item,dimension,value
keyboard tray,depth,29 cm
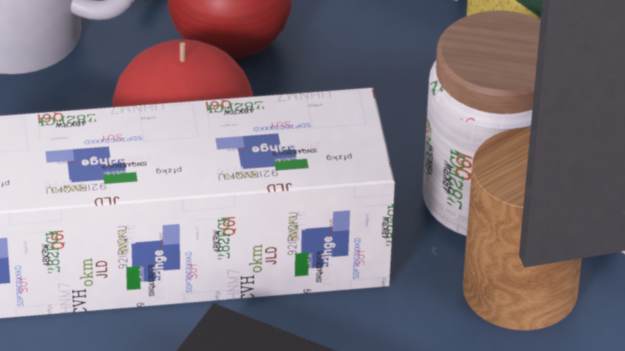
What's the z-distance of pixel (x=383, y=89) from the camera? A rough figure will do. About 156 cm.
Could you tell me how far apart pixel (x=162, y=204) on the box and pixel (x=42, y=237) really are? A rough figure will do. About 6 cm.
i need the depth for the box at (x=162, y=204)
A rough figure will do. About 140 cm.
